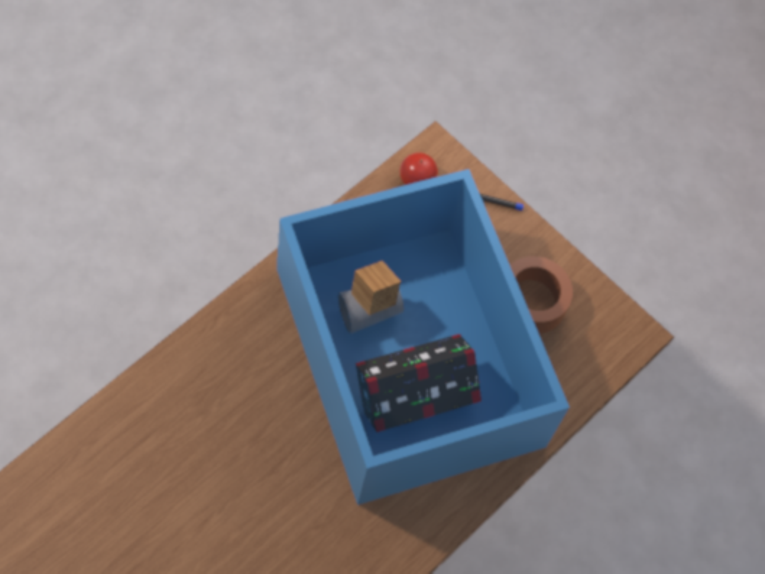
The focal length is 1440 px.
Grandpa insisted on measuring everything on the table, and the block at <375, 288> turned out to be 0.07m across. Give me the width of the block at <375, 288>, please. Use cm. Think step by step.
Actual span ~ 7.0 cm, as given
So the width is 7.0 cm.
